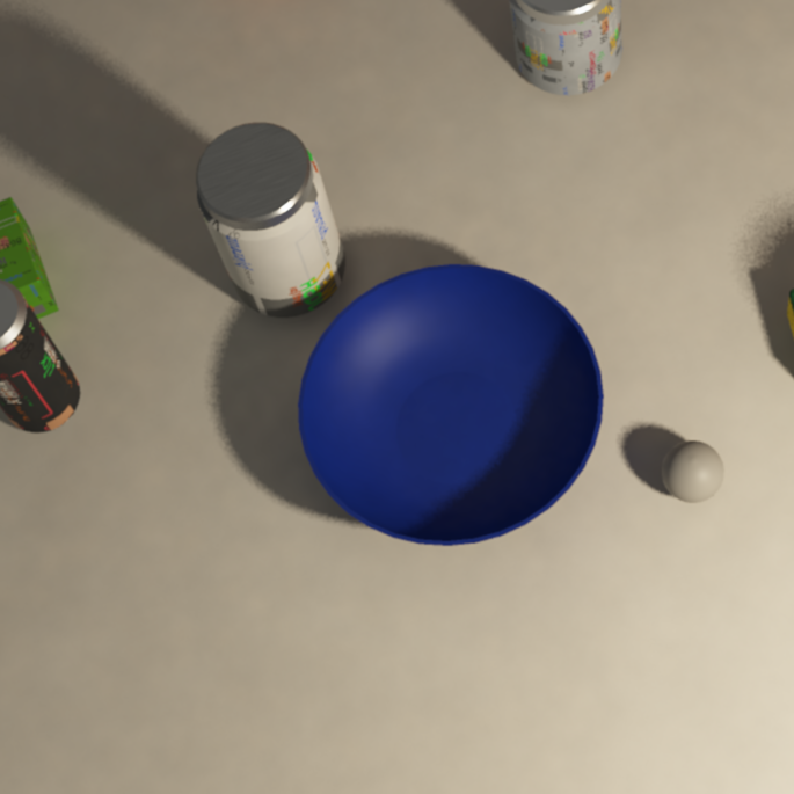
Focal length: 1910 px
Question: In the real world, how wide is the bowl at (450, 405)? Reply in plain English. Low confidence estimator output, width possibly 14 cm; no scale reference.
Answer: In reality, the bowl at (450, 405) is 19.7 cm wide.

